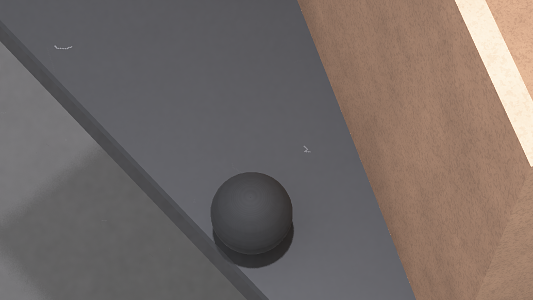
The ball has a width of 4 centimeters.
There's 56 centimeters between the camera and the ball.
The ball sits 56 centimeters from the camera.
